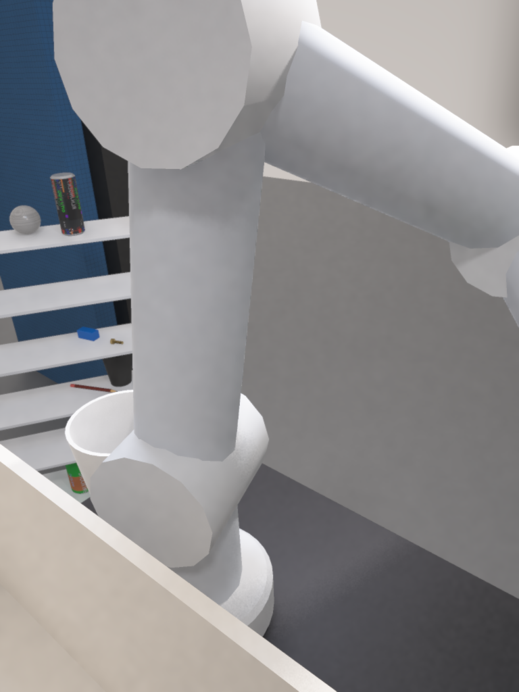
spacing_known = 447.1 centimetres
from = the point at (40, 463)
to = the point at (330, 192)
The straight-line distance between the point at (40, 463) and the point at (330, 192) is 447.1 centimetres.
